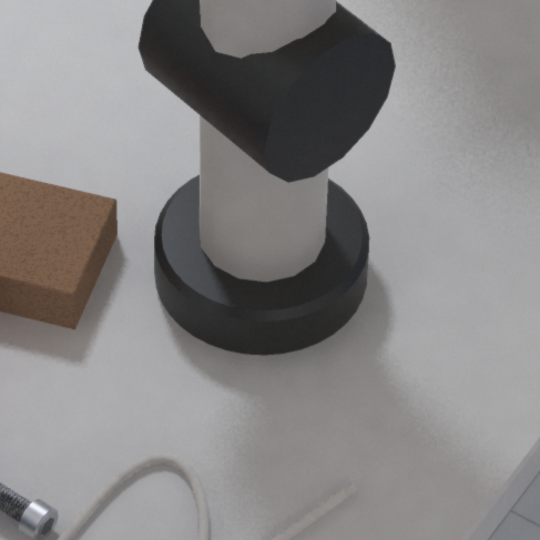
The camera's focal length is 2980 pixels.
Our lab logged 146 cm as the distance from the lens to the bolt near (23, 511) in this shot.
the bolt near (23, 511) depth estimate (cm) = 146
